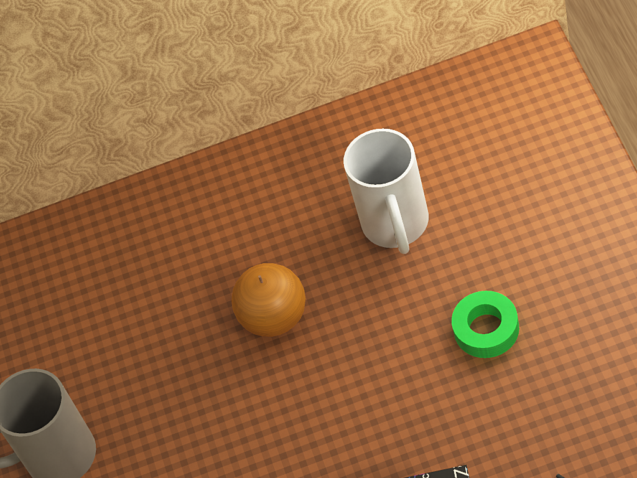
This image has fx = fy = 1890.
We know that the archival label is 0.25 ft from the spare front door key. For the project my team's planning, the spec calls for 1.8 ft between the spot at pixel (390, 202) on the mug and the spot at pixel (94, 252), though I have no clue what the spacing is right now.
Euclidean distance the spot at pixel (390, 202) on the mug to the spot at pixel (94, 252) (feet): 1.1
